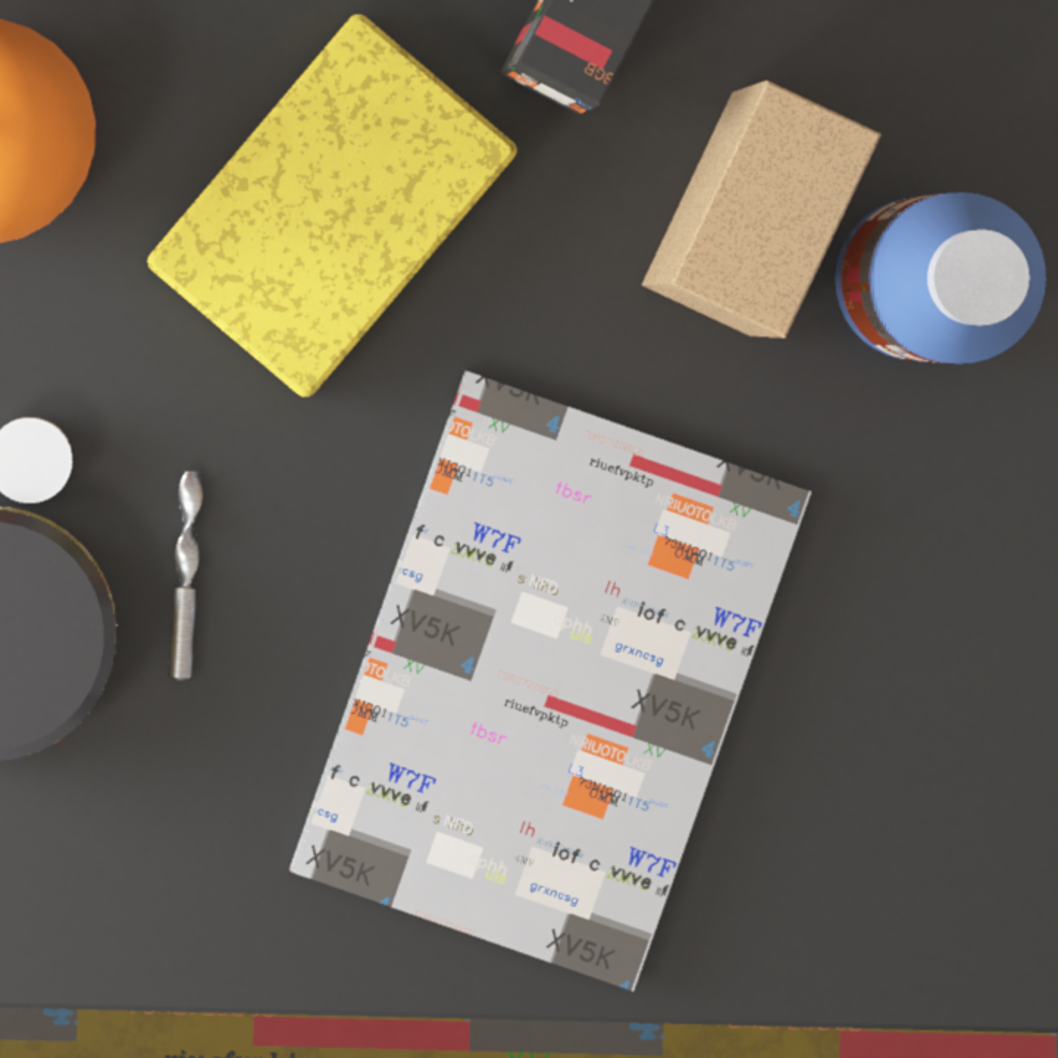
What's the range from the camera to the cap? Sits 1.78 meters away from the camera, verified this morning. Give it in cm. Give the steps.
Depth ≈ 178.0 cm (from the question)
No estimate is needed, so the answer is 178.0 cm.
